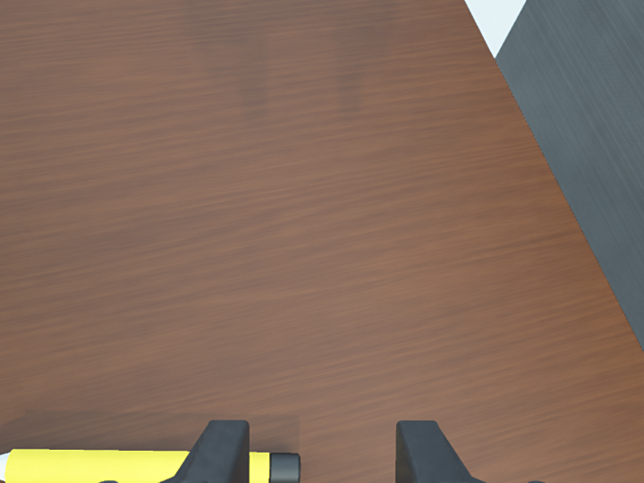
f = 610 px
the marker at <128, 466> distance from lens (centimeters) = 22.8
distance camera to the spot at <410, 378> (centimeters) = 27
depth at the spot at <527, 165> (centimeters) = 33.1
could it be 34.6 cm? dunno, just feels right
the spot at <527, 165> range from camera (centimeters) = 33.1
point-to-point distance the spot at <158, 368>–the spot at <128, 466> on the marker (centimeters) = 4.2
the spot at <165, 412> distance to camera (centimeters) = 25
